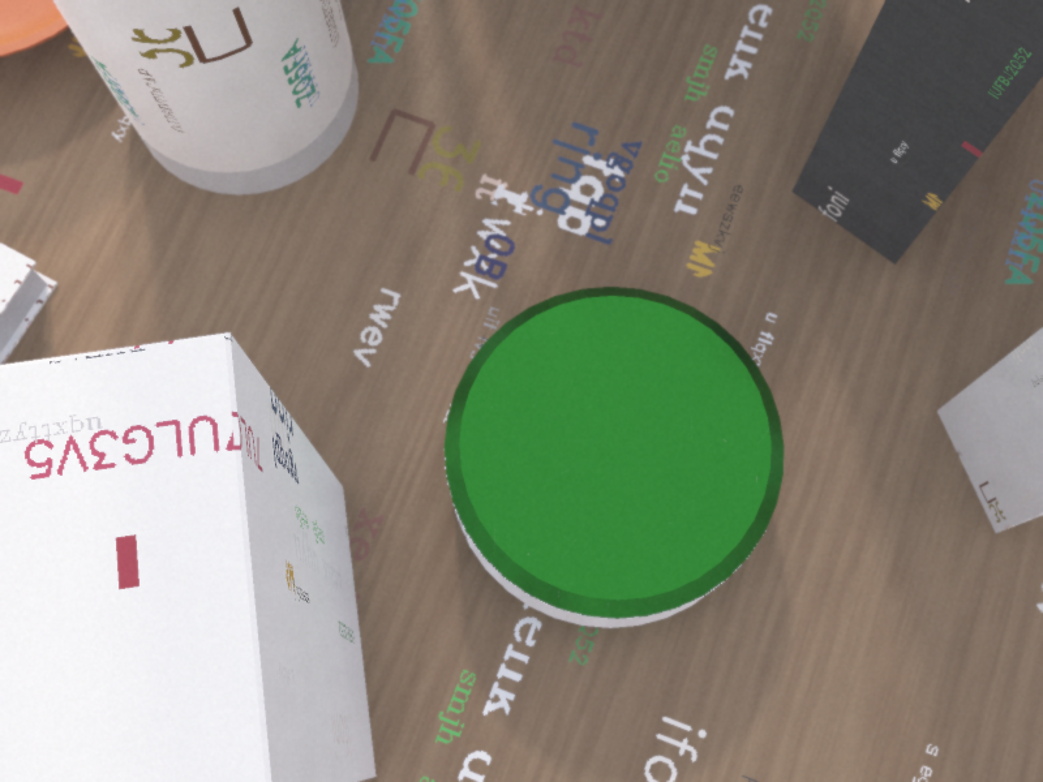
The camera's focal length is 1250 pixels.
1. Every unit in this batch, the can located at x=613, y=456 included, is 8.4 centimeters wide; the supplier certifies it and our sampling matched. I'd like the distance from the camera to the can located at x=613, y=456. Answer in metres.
0.307 m from the camera.
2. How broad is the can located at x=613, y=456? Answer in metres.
0.084 m
